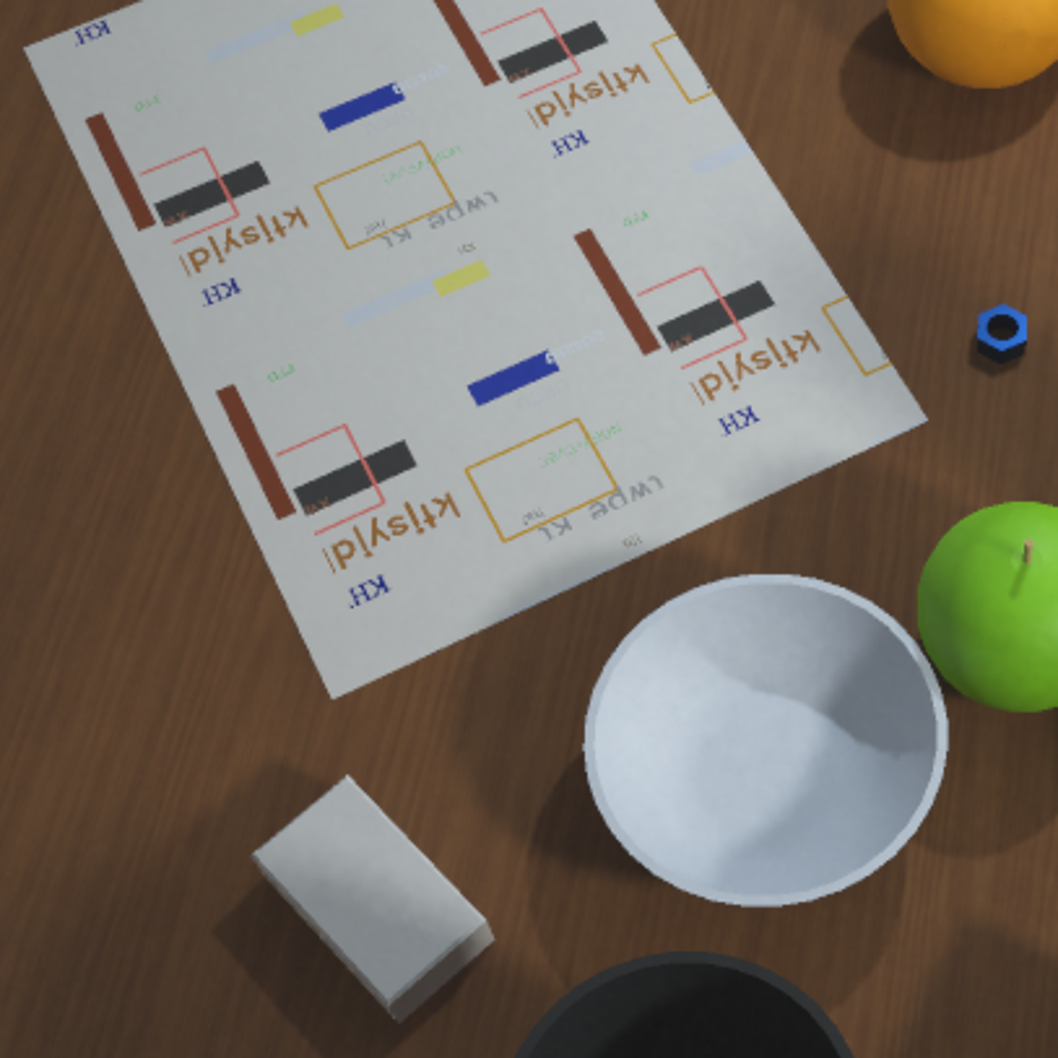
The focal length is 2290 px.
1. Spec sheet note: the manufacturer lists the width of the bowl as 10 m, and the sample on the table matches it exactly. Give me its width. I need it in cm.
That 10 m doesn't fit this picture. I'd estimate 10.4 cm.
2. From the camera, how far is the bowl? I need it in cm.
69 cm
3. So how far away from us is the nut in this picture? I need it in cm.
74.8 cm
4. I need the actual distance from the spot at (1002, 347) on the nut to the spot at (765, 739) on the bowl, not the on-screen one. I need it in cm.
15.7 cm
